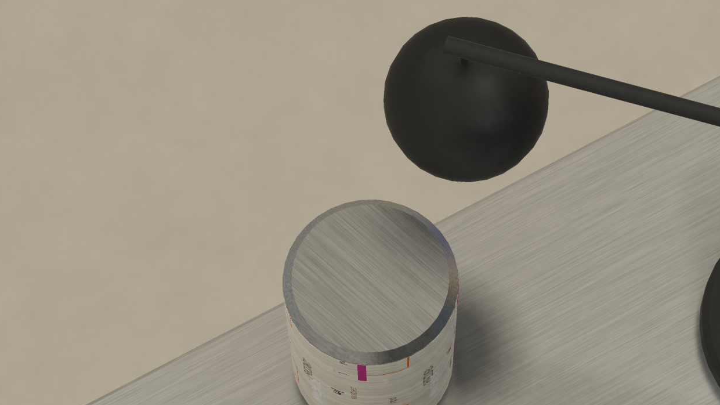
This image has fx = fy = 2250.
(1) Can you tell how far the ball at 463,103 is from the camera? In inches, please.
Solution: 34.8 in
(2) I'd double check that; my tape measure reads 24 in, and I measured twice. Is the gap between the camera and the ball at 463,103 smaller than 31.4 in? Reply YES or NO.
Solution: YES
